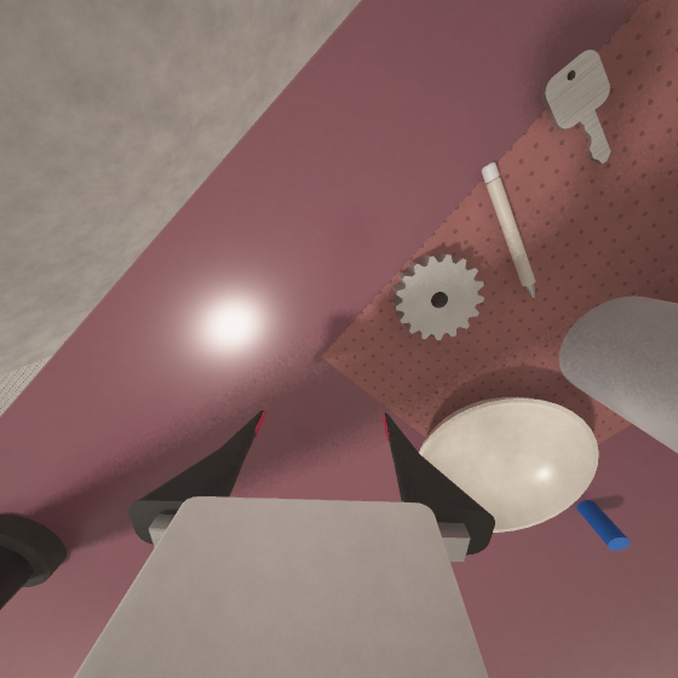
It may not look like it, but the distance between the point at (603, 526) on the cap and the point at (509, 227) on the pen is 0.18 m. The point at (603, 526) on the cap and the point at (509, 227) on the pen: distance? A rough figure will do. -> 0.18 m
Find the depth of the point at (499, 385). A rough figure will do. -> 0.14 m
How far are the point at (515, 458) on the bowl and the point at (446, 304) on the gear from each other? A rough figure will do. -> 0.11 m
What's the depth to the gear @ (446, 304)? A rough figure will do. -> 0.11 m
